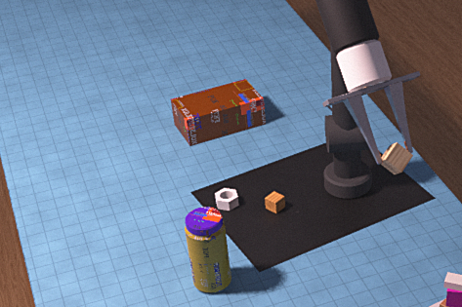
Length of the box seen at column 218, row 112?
Estimated 18 centimeters.

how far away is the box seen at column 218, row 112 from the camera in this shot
About 182 centimeters.

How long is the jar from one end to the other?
Around 14 centimeters, longest side.

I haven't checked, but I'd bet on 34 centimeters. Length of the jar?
Looks like 14 centimeters.

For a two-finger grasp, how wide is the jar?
I'd estimate 6 centimeters.

